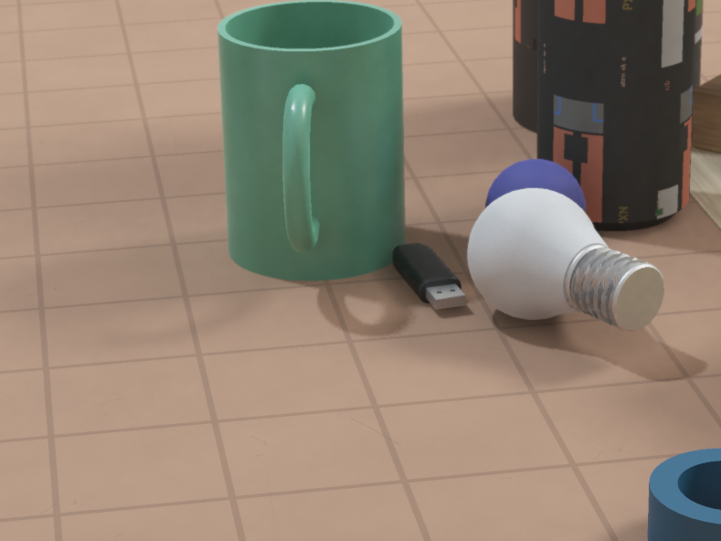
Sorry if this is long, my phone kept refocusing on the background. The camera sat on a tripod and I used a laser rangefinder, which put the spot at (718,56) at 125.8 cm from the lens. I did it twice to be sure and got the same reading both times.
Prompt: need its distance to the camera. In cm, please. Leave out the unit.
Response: 125.8

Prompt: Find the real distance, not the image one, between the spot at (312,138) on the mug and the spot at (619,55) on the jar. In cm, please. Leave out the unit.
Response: 14.4

